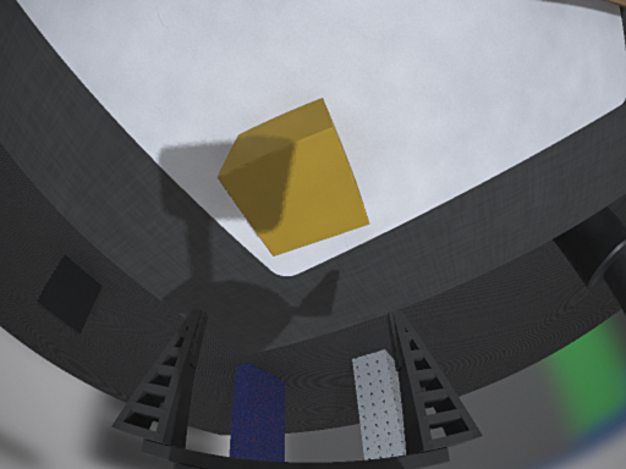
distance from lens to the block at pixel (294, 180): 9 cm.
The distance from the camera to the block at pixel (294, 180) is 9 cm.
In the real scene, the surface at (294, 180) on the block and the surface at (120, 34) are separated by 10.4 cm, point to point.
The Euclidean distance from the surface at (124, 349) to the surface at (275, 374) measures 122.3 cm.
